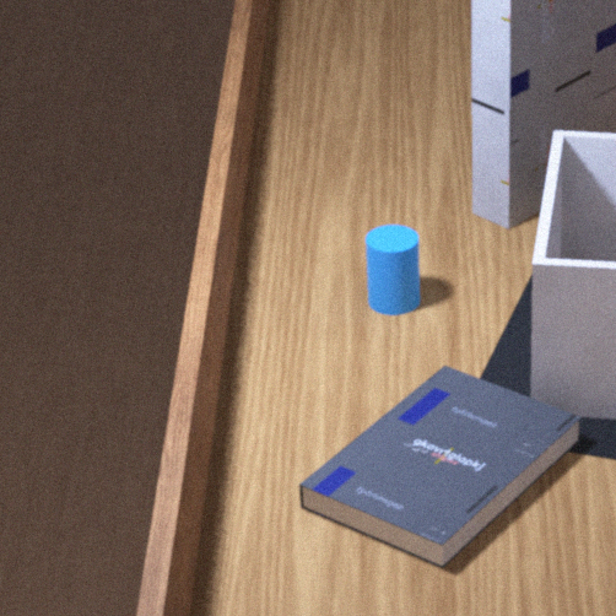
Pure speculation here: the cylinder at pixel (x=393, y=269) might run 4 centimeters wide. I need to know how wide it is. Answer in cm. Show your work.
Distance from the camera: about 217.9 cm
Edges: (367, 271), (418, 269)
Apparent span = sqrt((418 - 367)^2 + (271 - 269)^2) = 51 px
Focal length: about 2130 px
True span = distance from the camera * apparent span / focal length = 217.9 * 51 / 2130 = 5.2 cm
